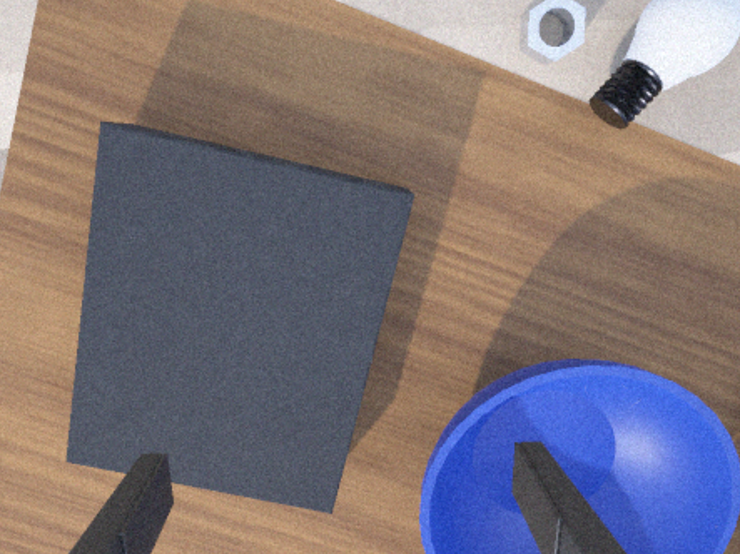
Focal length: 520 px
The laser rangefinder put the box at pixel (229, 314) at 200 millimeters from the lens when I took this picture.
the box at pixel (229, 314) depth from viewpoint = 200 millimeters.
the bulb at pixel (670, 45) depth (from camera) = 184 millimeters.
